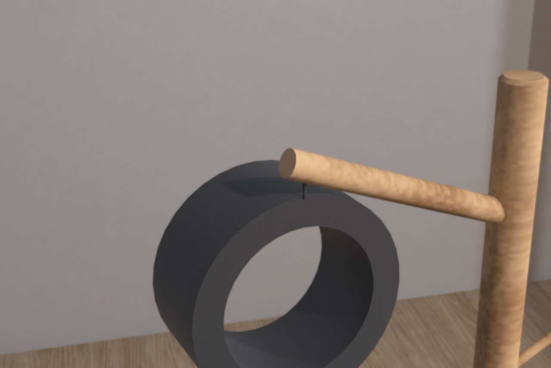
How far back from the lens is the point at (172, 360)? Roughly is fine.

approximately 266 cm

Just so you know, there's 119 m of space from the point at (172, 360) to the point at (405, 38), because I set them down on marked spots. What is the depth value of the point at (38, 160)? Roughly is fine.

approximately 251 cm

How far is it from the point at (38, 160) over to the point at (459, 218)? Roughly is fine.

approximately 136 cm

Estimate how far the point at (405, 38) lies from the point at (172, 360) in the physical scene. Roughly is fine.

It looks closer to 119 cm, so I'd double-check that 119 m.

